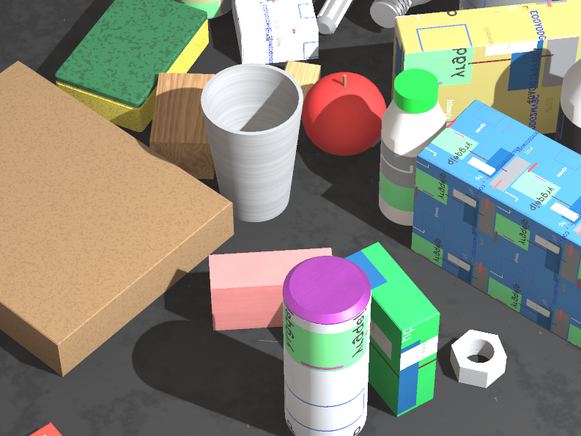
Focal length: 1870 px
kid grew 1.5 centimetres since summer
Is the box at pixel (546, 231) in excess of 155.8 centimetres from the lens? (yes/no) no
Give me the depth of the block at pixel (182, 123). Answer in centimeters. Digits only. 134.3
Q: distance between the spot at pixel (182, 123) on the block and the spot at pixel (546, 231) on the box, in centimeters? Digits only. 29.3
